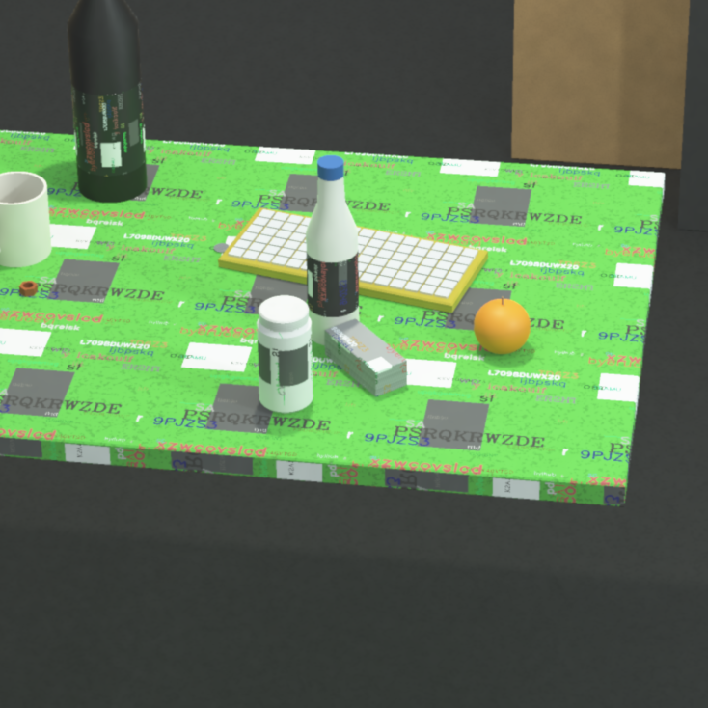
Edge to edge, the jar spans 0.06 m.
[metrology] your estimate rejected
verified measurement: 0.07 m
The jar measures 0.07 m across.
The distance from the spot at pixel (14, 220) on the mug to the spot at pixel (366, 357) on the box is 0.59 m.
